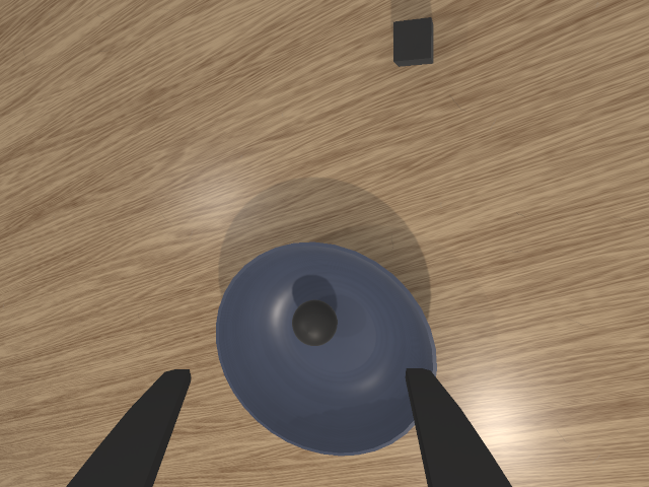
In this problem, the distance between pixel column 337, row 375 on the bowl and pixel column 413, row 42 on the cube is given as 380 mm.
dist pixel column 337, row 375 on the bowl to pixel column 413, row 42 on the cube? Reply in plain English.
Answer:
The 3D distance between pixel column 337, row 375 on the bowl and pixel column 413, row 42 on the cube comes to 380 mm.
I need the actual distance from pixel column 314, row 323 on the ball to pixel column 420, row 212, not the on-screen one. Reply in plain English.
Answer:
Straight-line distance, pixel column 314, row 323 on the ball to pixel column 420, row 212: 165 mm.
